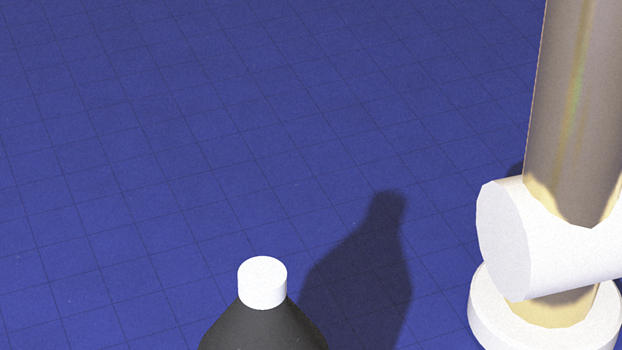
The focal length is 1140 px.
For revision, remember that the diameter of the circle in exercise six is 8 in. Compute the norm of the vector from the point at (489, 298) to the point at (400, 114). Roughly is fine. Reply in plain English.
The 3D distance between the point at (489, 298) and the point at (400, 114) comes to 13 in.
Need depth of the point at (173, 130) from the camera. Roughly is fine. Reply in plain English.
The point at (173, 130) sits 51 in from the camera.
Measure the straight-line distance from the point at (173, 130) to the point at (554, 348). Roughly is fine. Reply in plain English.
The 3D distance between the point at (173, 130) and the point at (554, 348) comes to 20 in.
